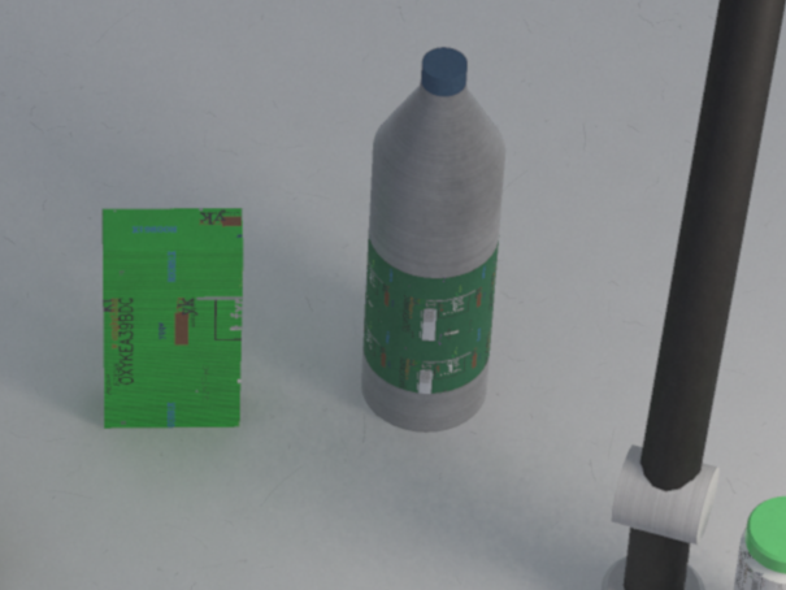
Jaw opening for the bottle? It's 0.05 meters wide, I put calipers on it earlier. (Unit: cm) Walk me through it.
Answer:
Physical size = 5.0 cm (your figure)
No estimate is needed, so the answer is 5.0 cm.
